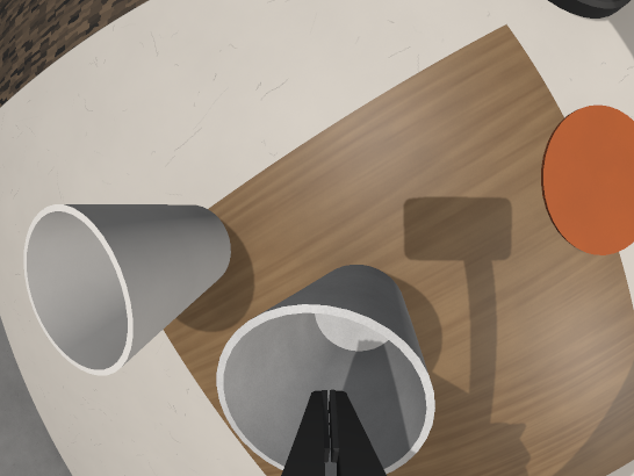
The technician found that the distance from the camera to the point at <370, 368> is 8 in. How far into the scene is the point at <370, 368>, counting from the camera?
8 in
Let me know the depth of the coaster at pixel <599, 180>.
7 in
